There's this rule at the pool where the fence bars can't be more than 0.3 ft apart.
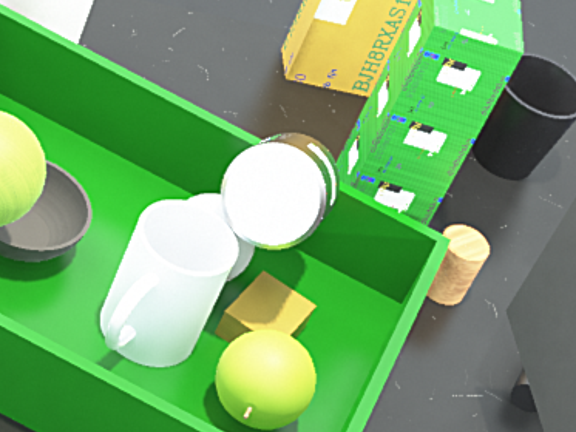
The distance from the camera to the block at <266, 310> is 4.9 ft.
